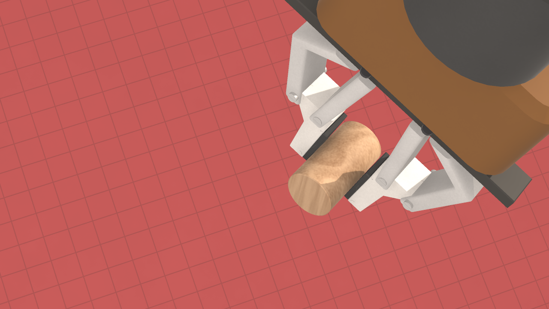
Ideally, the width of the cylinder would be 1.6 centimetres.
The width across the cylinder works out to 2.3 centimetres.
